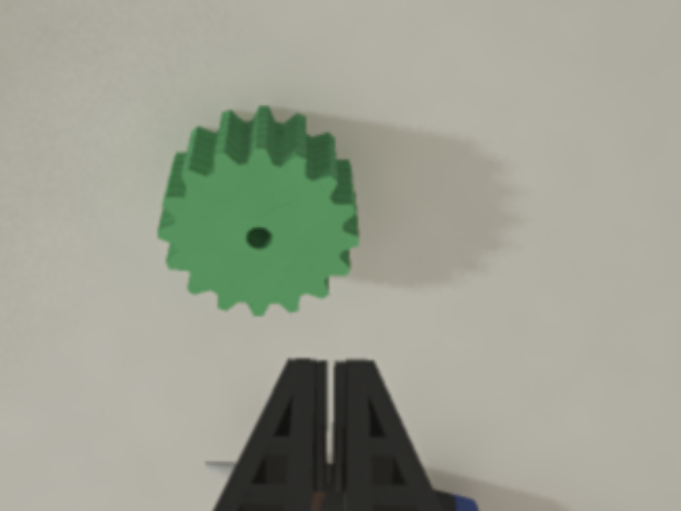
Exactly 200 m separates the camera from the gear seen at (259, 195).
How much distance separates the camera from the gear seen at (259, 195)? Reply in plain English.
That 200 m doesn't fit this picture. I'd estimate 199 mm.
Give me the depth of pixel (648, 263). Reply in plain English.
It's 239 mm away.
